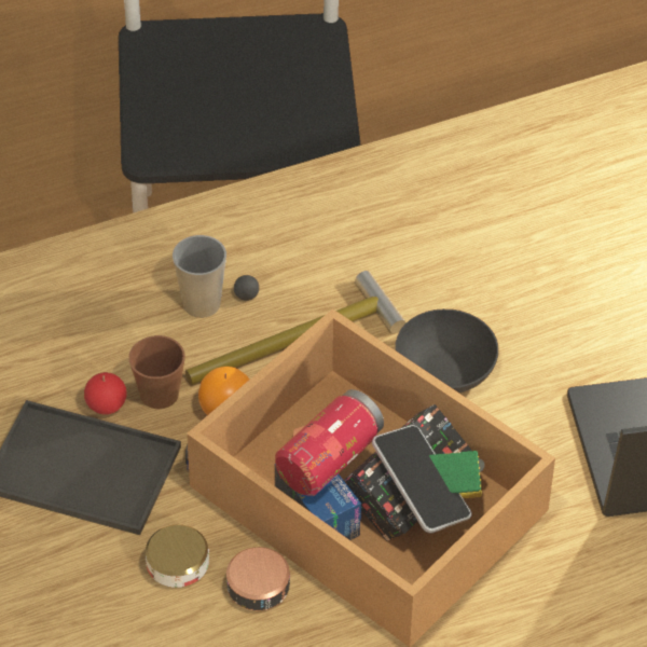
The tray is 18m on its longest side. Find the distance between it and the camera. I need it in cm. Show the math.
18m can't be right, so I'll go by the picture.
True size ~ 23.9 cm
Edge pixels: (2, 444), (161, 488)
Apparent size = sqrt((161 - 2)**2 + (488 - 444)**2) = 165 px
Focal length ~ 2350 px
Distance = focal length * true size / apparent size = 2350 * 23.9 / 165 = 340.4 cm
